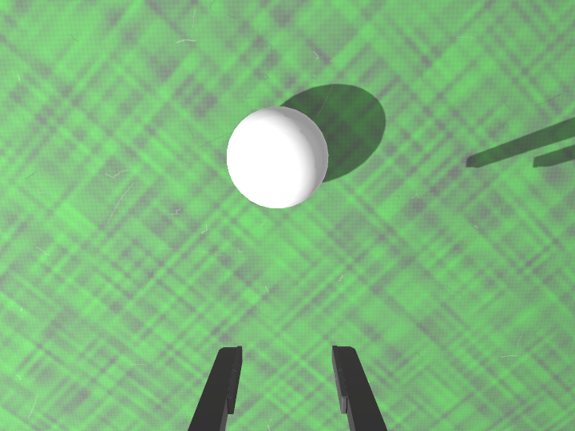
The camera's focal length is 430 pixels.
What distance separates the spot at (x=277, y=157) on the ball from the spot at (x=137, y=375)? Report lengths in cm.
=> From the spot at (x=277, y=157) on the ball to the spot at (x=137, y=375) it is 15.2 centimeters.
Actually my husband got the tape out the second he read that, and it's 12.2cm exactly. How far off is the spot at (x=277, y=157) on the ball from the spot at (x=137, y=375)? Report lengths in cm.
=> The straight-line distance between the spot at (x=277, y=157) on the ball and the spot at (x=137, y=375) is 12.2 centimeters.
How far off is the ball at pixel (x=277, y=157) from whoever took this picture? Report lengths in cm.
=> The distance from the camera to the ball at pixel (x=277, y=157) is 12.7 centimeters.
